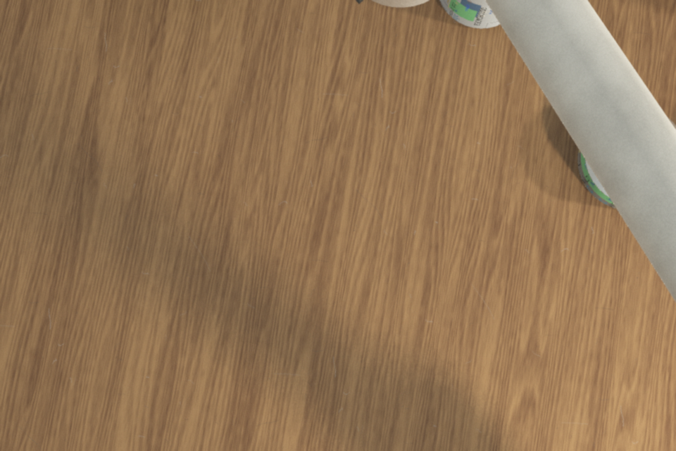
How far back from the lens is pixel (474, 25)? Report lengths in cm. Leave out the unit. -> 92.7
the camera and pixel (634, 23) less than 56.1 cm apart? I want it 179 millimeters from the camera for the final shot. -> No
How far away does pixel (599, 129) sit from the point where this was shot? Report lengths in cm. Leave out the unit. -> 47.3
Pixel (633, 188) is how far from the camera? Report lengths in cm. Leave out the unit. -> 46.2
